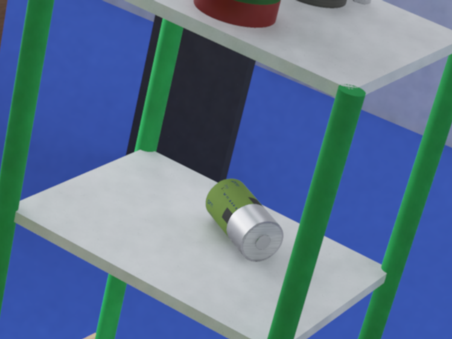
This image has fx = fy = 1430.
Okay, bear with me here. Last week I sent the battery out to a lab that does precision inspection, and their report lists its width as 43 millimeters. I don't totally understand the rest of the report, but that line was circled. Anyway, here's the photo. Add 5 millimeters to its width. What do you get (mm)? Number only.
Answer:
48
